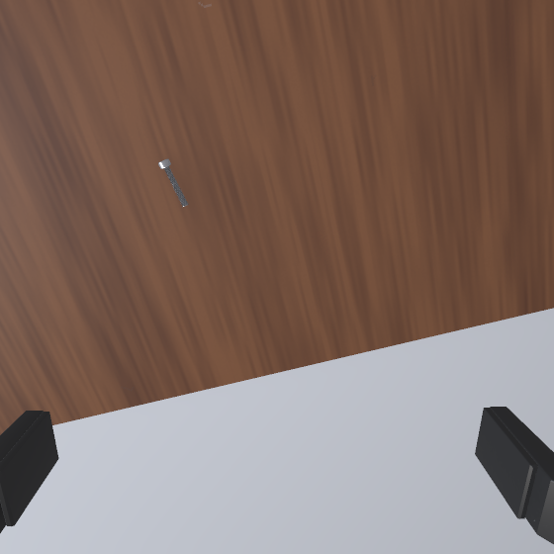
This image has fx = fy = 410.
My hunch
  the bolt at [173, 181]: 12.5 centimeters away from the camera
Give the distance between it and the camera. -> 16.8 centimeters
